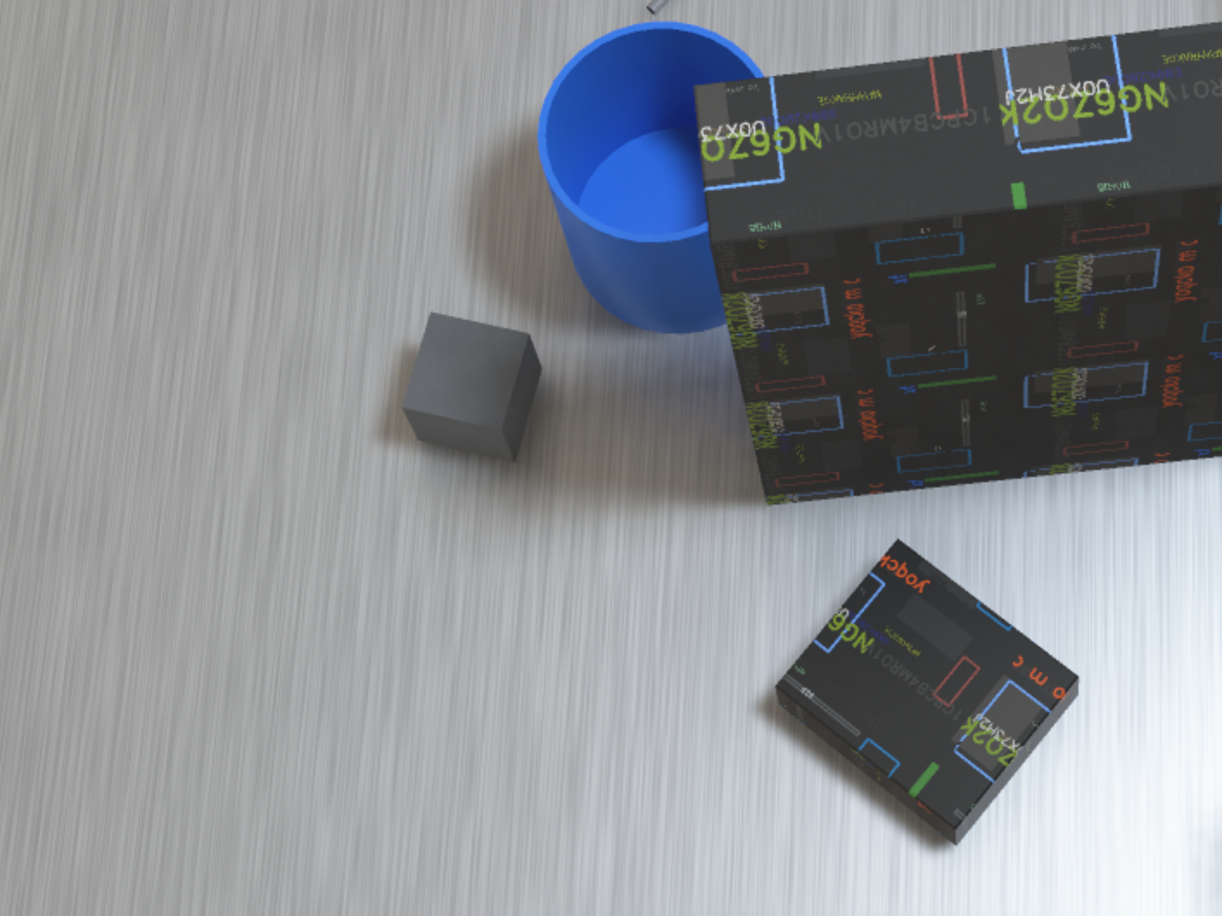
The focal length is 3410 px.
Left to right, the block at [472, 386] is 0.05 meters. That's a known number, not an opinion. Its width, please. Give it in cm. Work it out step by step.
Real span ≈ 5.0 cm (given)
So the width is 5.0 cm.
